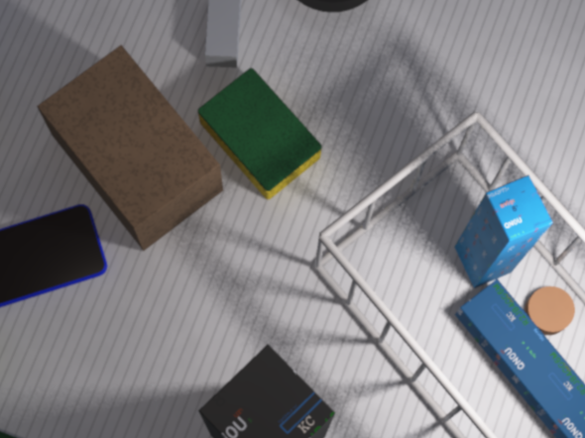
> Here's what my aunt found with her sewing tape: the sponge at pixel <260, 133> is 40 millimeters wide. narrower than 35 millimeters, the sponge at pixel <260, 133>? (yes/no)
No.
